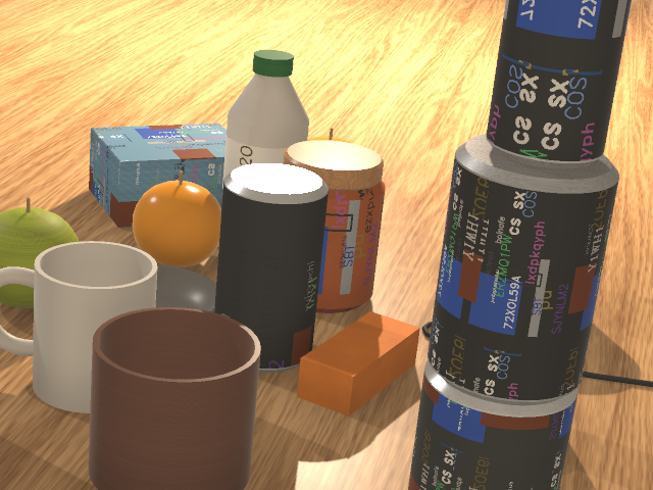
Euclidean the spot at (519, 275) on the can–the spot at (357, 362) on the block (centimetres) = 25.4
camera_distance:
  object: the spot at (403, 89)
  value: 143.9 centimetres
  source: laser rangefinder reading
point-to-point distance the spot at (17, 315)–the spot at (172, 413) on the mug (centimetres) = 24.3
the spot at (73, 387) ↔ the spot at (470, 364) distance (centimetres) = 25.8
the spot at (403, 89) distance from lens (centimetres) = 143.9
